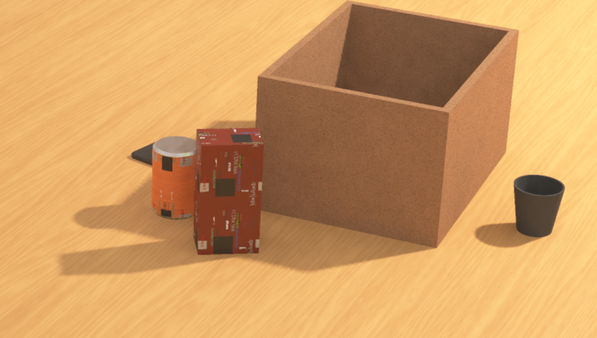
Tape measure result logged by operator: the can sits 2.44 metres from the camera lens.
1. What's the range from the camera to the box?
around 2.34 metres
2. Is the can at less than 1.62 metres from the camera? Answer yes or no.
no
